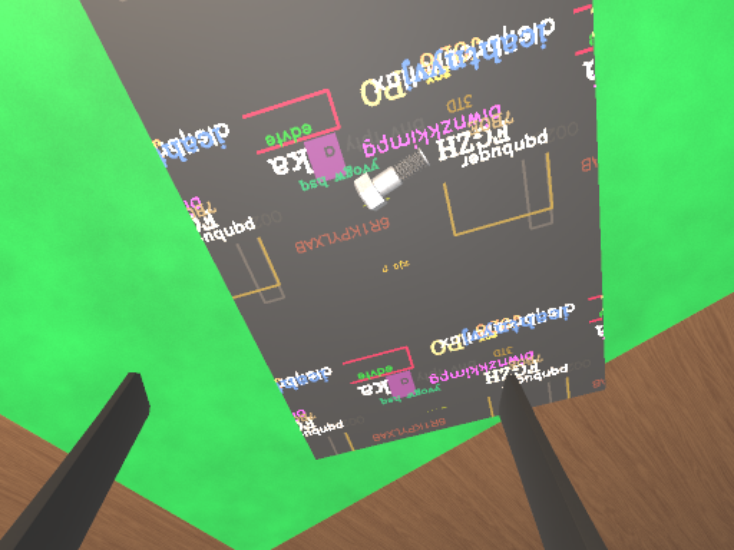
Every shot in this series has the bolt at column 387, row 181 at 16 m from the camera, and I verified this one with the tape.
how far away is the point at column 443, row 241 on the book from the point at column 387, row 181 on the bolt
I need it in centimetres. around 3.9 centimetres
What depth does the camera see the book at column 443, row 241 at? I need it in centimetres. around 18.3 centimetres
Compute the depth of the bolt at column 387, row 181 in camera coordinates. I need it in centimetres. About 15.9 centimetres, going by the photo. Is 16 m a typo?
